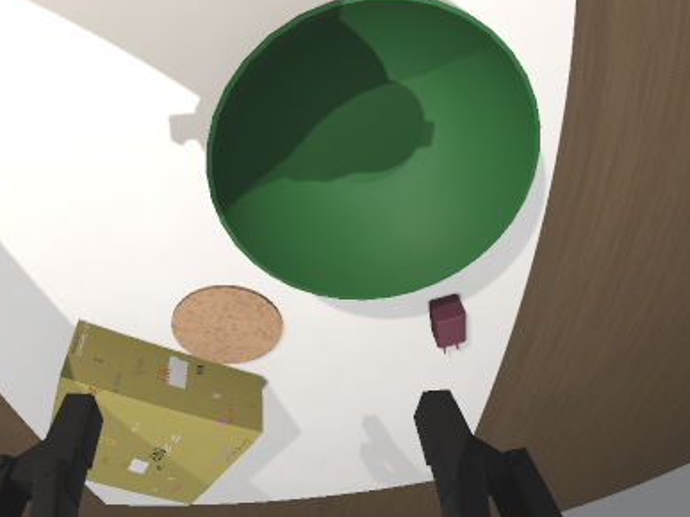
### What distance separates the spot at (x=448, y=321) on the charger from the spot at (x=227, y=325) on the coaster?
19 centimeters.

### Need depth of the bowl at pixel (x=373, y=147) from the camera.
31 centimeters.

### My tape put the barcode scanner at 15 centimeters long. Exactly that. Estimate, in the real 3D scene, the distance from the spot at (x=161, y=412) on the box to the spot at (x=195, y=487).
16 centimeters.

